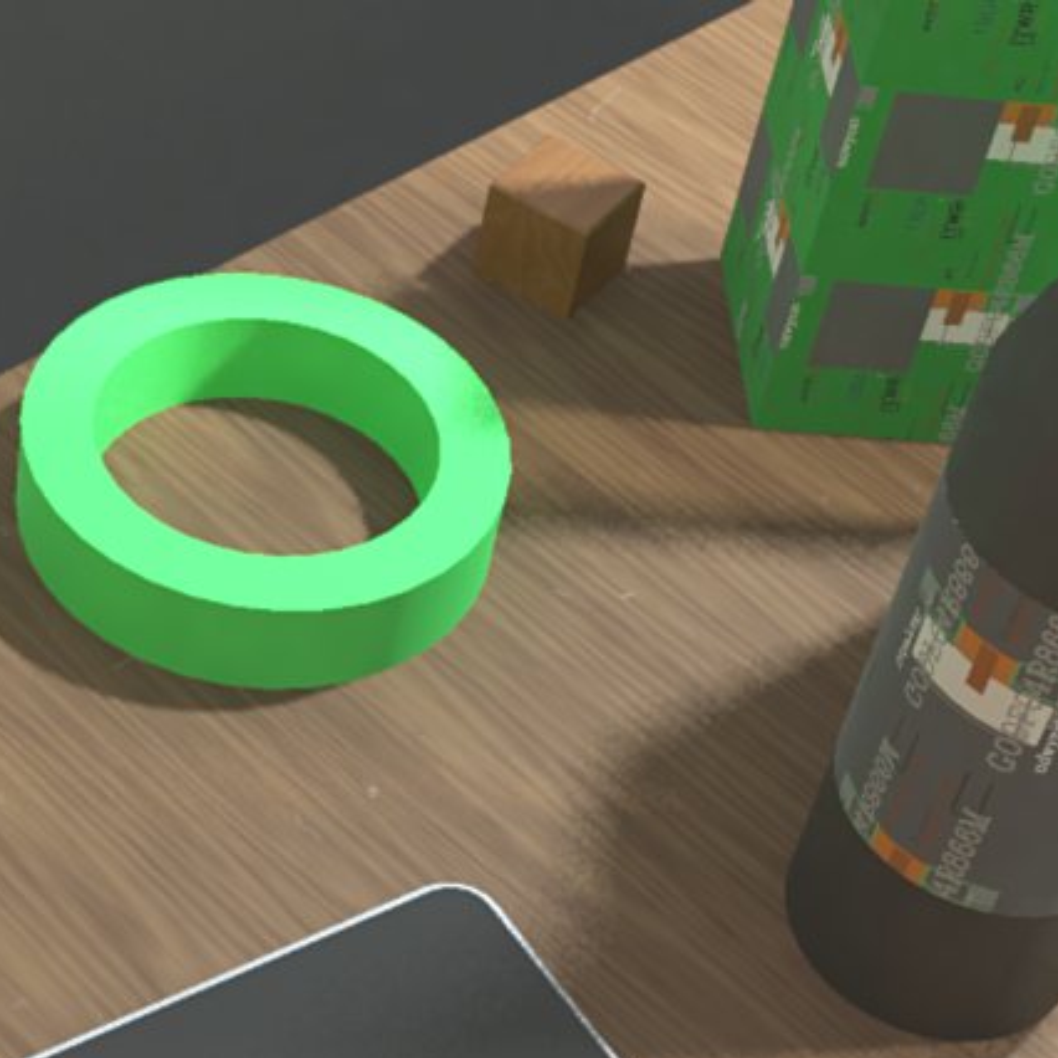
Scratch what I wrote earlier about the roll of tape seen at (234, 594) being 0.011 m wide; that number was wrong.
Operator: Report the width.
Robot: Around 0.104 m
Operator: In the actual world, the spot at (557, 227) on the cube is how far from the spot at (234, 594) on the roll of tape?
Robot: Around 0.15 m
